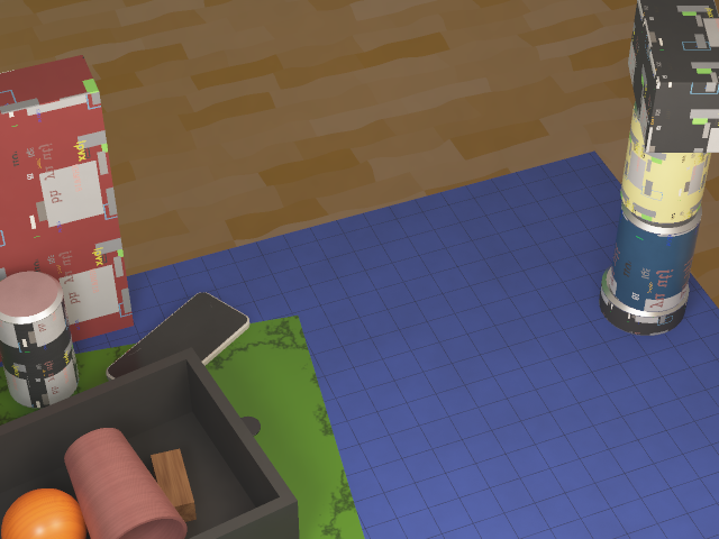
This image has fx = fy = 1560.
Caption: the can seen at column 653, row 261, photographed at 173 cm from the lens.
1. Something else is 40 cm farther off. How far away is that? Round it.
213 cm
